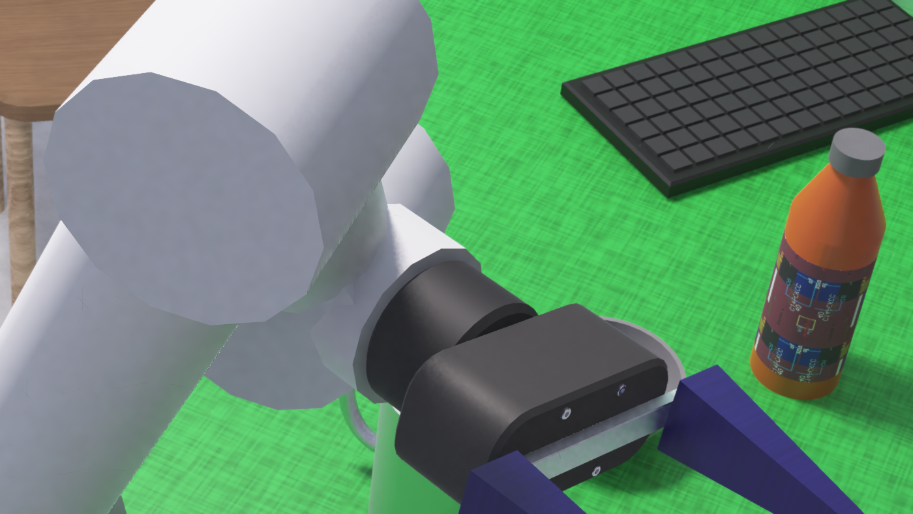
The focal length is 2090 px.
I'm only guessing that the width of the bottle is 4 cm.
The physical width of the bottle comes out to 6 cm.
